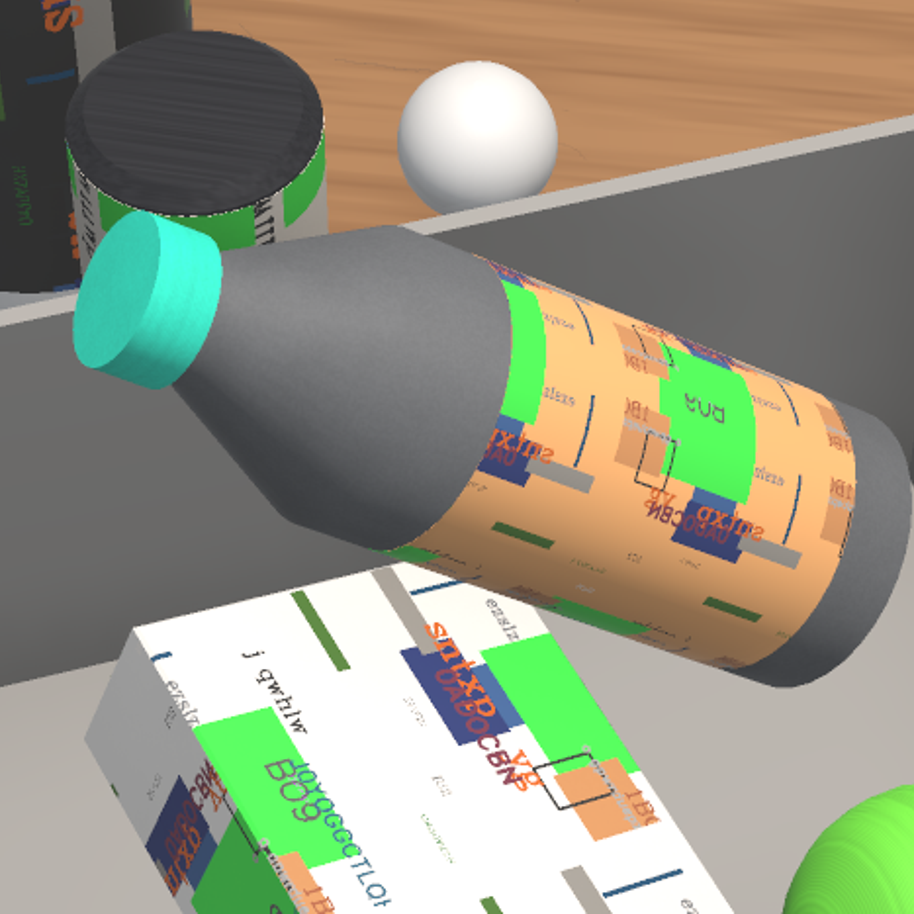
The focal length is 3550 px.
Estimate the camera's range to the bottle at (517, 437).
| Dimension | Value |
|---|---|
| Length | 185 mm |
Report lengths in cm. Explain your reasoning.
True span = 18.5 cm (your figure)
Edge pixels: (87, 272), (890, 589)
Span in the image = √((890 - 87)² + (589 - 272)²) = 863 px
Depth = focal length · true span / span in the image = 3550 · 18.5 / 863 = 76.1 cm
